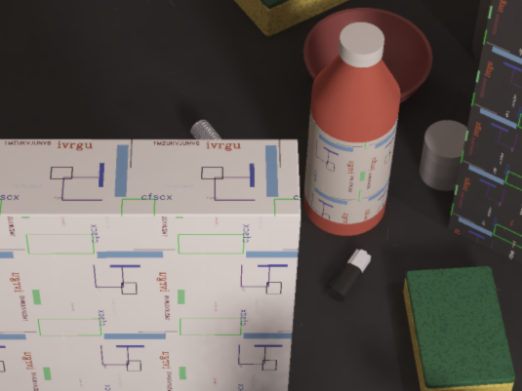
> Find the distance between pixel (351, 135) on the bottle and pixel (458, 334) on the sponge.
Somewhere around 15.8 cm.
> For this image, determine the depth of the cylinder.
That's 121.8 cm.
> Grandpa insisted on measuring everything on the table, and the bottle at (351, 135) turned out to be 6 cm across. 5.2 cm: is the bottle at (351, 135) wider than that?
Yes.
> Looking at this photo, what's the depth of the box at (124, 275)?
91.3 cm from the camera.
